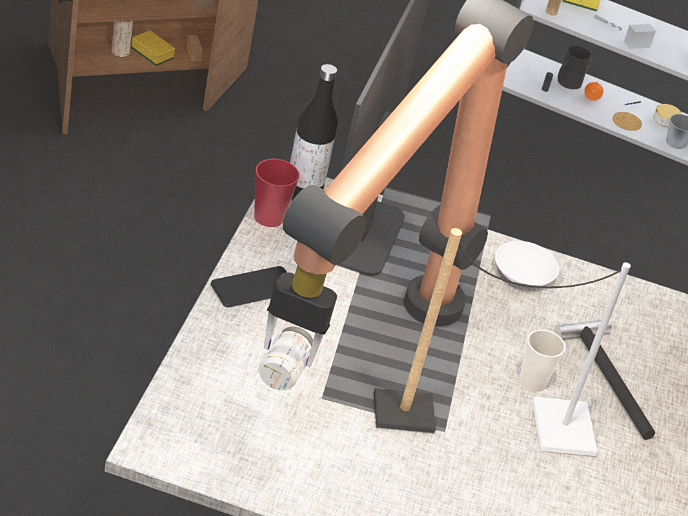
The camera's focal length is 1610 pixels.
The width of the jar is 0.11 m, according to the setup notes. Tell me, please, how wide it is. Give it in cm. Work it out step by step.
True size = 11.0 cm (as stated)
No estimate is needed, so the answer is 11.0 cm.
